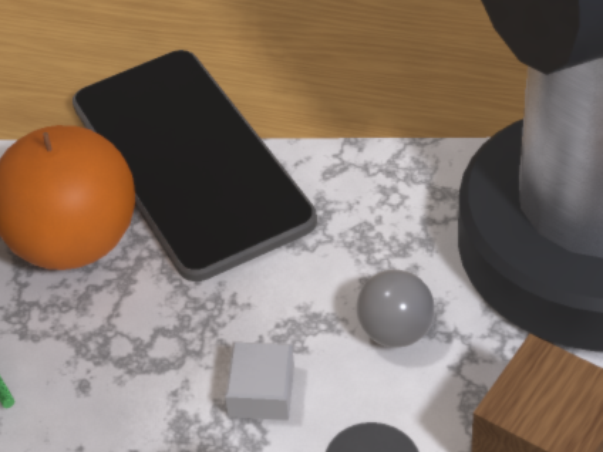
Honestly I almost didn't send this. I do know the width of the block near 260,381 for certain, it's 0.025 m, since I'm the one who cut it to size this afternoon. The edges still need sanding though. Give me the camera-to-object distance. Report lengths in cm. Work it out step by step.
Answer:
Physical size: about 2.5 cm, as given
Edges: (227, 378), (291, 382)
Apparent size = sqrt((291 - 227)^2 + (382 - 378)^2) = 64 px
Focal length: about 1360 px
Distance = focal length * physical size / apparent size = 1360 * 2.5 / 64 = 53.1 cm
